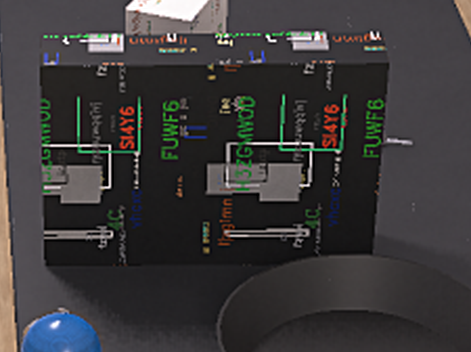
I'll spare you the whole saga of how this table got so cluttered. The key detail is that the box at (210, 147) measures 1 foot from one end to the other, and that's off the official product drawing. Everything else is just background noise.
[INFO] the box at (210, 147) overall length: 1 foot.
